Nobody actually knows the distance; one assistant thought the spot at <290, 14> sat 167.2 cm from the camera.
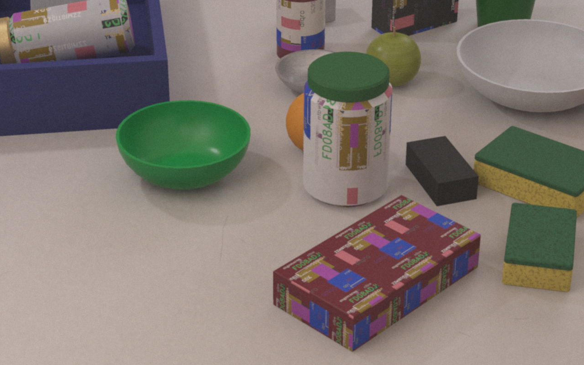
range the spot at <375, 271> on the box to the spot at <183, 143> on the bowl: 31 cm
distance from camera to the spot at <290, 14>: 154 cm
